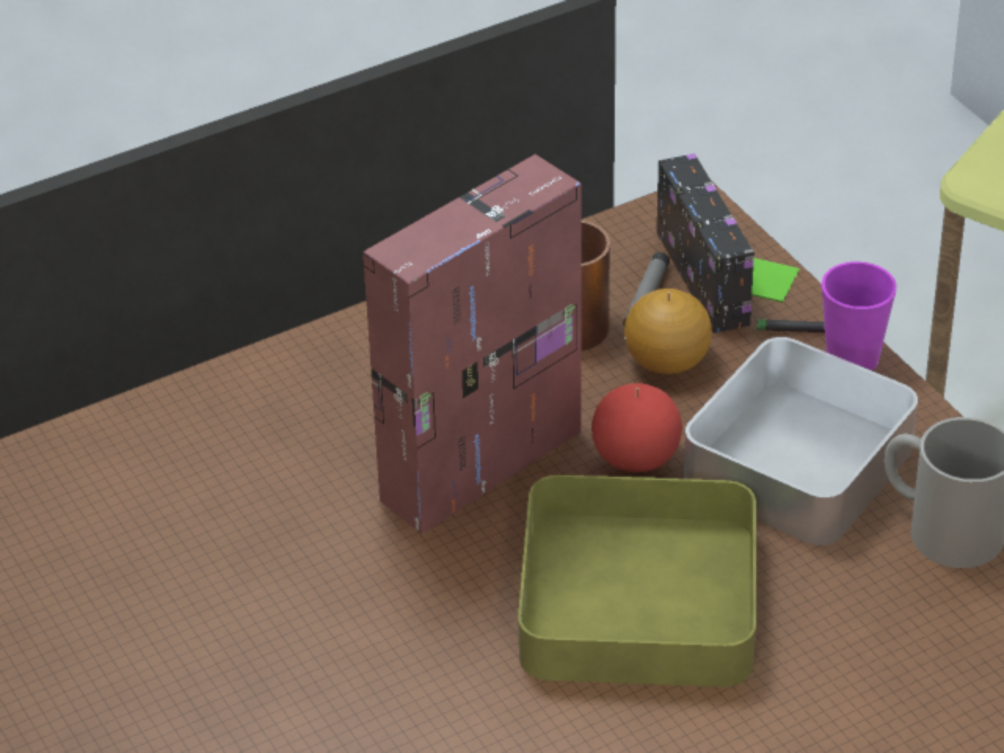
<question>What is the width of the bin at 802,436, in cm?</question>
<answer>17cm</answer>
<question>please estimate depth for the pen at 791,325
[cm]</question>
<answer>264cm</answer>
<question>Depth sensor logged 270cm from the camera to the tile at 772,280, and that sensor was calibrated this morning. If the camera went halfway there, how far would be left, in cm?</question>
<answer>135cm</answer>
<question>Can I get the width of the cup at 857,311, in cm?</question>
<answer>6cm</answer>
